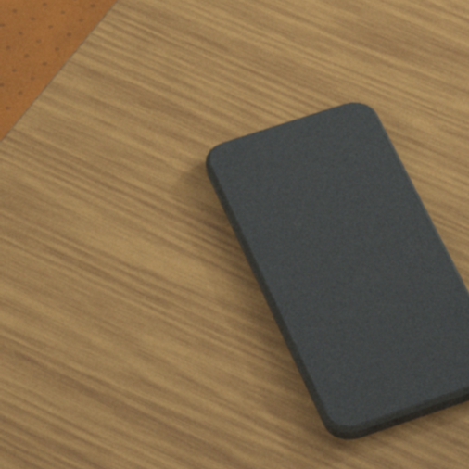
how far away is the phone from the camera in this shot 1.26 m.
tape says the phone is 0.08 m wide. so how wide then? 0.08 m.
